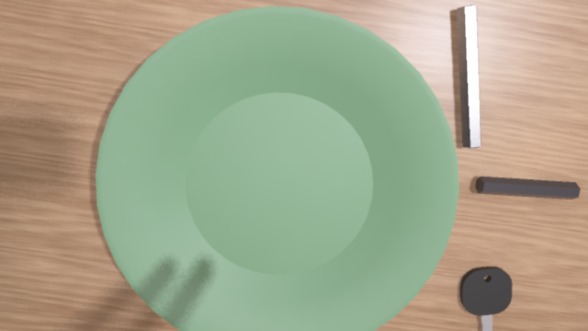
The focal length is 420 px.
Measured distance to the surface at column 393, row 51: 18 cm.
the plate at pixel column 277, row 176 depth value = 21 cm
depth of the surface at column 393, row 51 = 18 cm
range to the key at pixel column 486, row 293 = 22 cm
